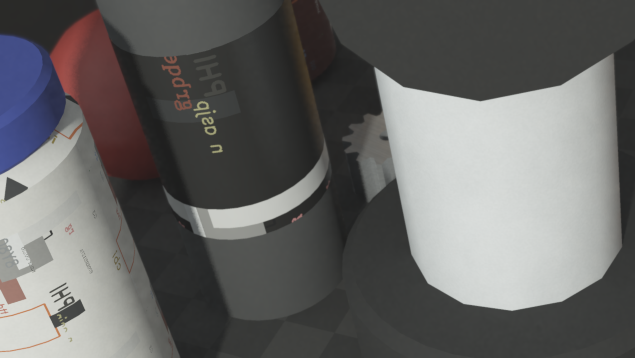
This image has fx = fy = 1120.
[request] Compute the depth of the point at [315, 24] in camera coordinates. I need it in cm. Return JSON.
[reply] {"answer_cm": 51}
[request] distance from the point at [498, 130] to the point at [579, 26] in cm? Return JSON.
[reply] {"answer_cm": 4}
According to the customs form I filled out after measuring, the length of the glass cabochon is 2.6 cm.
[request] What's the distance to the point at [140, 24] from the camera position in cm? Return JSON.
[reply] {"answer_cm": 34}
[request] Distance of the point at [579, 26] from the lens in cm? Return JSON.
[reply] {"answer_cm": 26}
